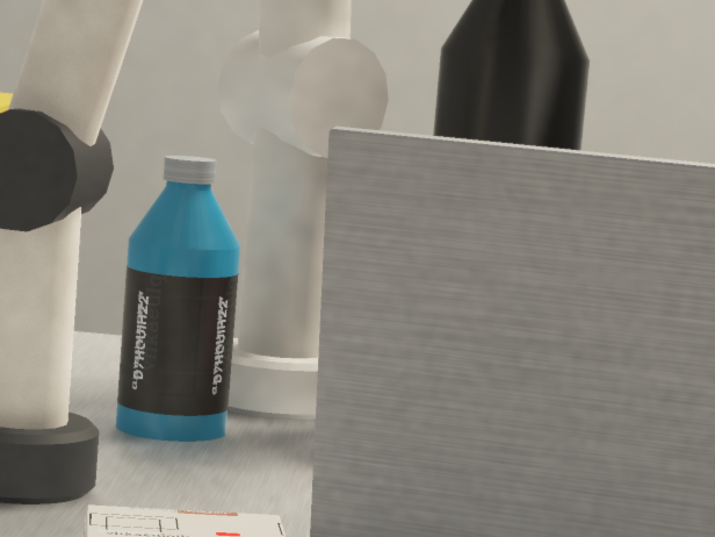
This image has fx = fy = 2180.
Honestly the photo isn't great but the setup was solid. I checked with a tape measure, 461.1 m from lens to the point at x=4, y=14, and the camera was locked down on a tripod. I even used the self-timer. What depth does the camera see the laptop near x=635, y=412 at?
Approx. 86.4 centimeters
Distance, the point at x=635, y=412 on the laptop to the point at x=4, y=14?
Approx. 388.9 centimeters
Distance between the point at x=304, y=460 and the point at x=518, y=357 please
Approx. 37 centimeters
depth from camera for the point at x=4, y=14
About 461.1 centimeters, going by the photo. Is 461.1 m a typo?
